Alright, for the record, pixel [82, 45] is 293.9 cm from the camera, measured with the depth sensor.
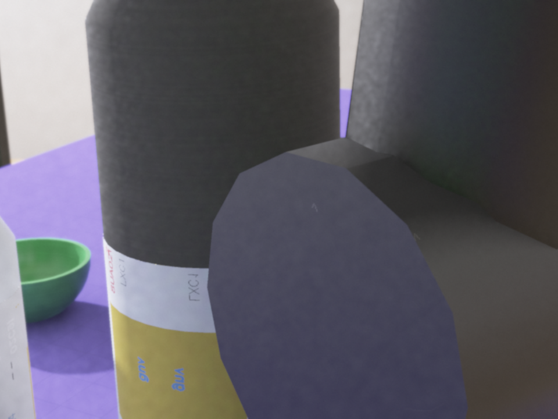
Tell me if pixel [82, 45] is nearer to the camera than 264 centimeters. No
